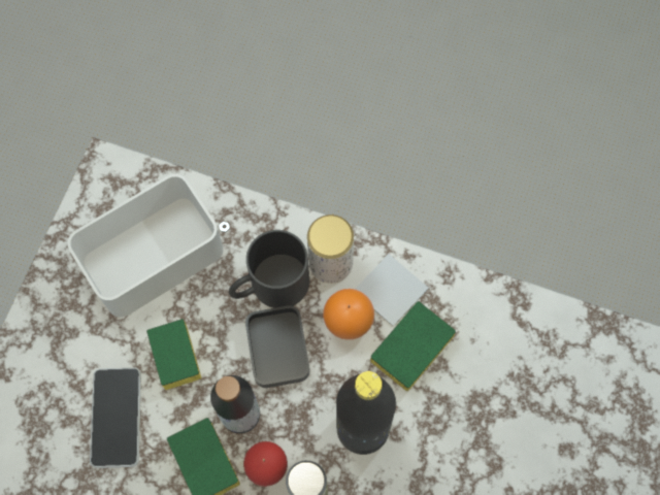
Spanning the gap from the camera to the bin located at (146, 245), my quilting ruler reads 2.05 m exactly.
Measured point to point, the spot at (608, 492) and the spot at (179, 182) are 0.98 m apart.
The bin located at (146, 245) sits 2.05 m from the camera.
